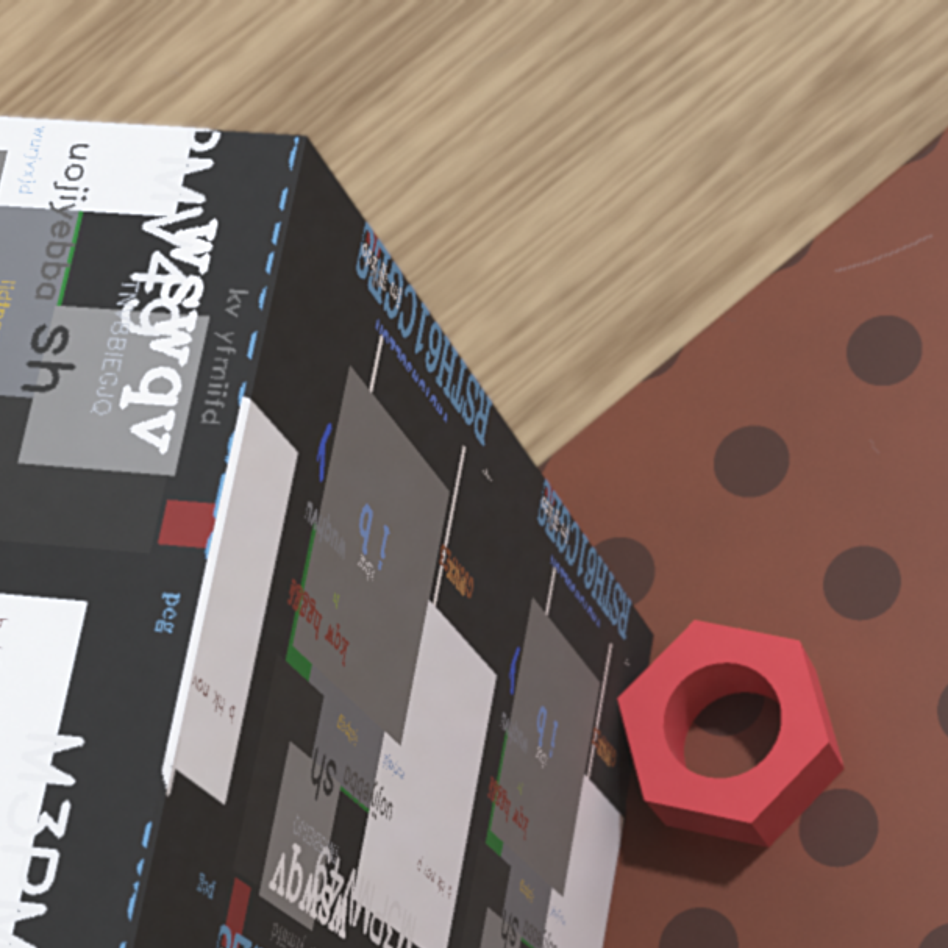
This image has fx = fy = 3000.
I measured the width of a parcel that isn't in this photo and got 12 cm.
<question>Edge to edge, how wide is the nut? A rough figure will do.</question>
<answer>4 cm</answer>
